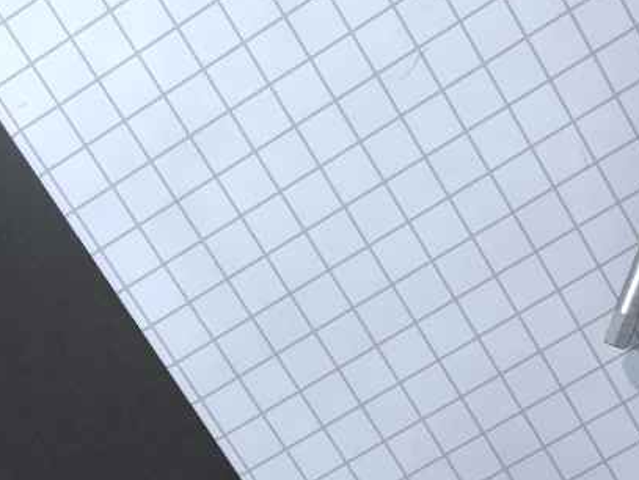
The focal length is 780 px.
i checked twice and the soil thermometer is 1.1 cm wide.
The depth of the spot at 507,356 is 23.4 cm.
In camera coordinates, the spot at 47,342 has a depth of 88.3 cm.
